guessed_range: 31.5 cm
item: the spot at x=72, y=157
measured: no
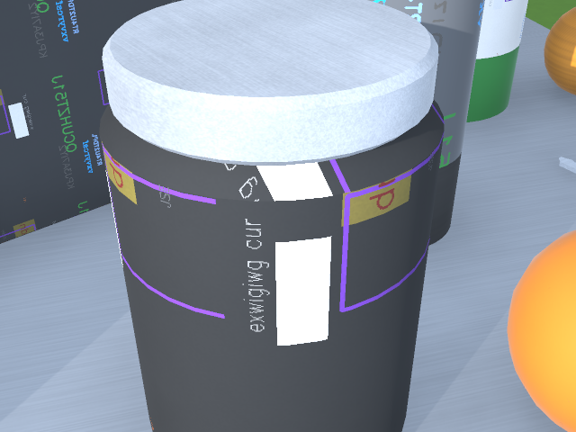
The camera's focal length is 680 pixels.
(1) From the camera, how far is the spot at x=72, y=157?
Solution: 31.3 cm.
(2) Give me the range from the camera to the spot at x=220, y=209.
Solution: 13.8 cm.
